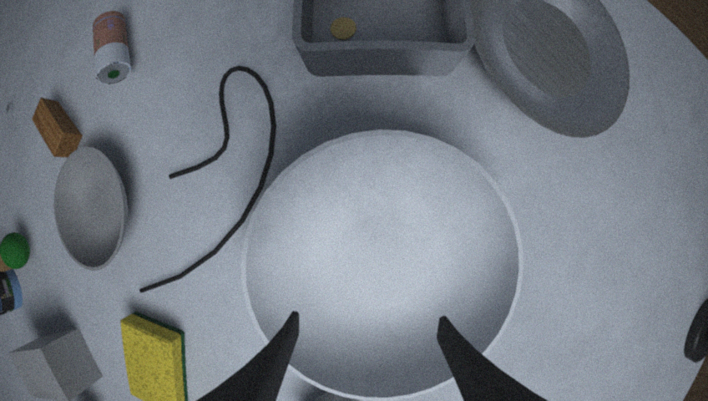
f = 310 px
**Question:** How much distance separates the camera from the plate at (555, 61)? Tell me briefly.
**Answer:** The plate at (555, 61) sits 7.7 inches from the camera.

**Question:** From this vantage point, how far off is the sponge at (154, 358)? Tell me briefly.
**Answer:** Seen from the camera, the sponge at (154, 358) lies at a depth of 7.7 inches.

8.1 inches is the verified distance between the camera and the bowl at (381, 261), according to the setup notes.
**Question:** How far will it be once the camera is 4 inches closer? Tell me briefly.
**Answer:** That comes to 4.1 inches.

